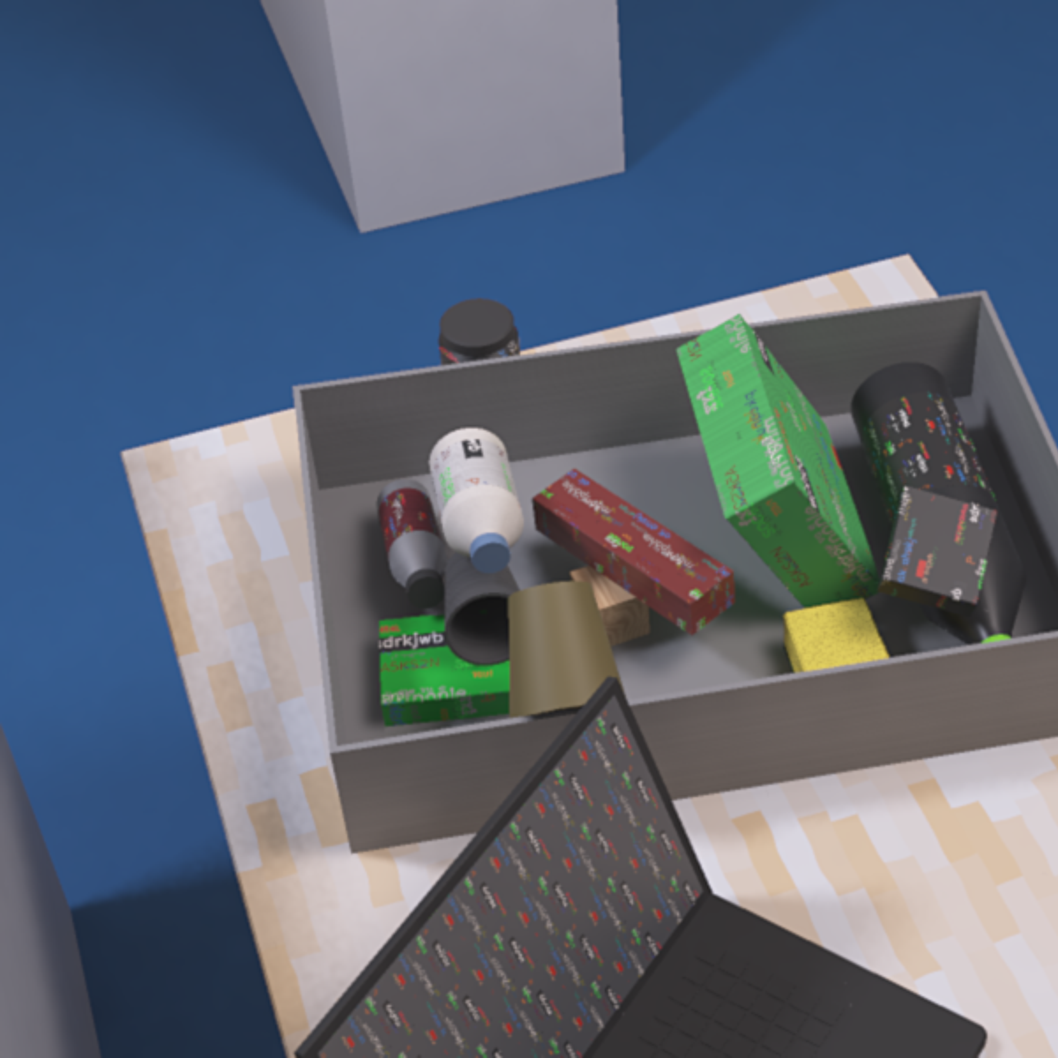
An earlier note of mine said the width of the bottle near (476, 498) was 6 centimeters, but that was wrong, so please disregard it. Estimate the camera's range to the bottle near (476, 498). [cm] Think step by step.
Actual size: about 6.0 cm
Edges: (440, 510), (515, 491)
Apparent size = sqrt((515 - 440)^2 + (510 - 491)^2) = 77 px
Focal length: about 2220 px
Distance = focal length * actual size / apparent size = 2220 * 6.0 / 77 = 173.0 cm
